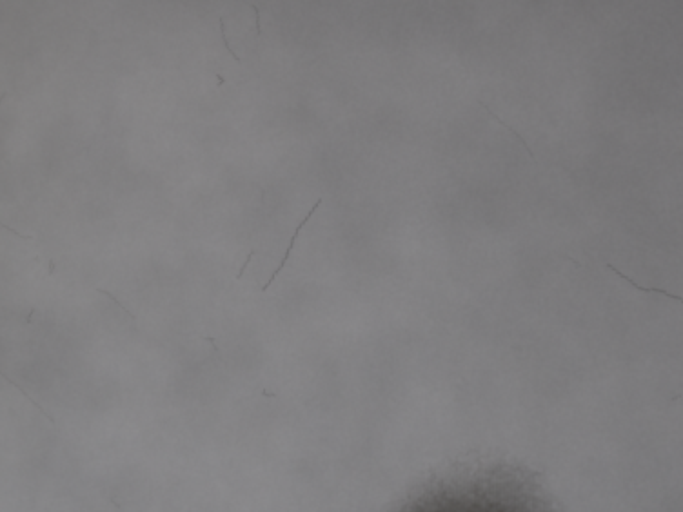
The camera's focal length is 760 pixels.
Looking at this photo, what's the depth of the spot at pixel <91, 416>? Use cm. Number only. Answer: 25.1
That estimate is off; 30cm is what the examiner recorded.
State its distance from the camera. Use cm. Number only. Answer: 30
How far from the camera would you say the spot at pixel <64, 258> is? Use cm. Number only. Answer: 29.5
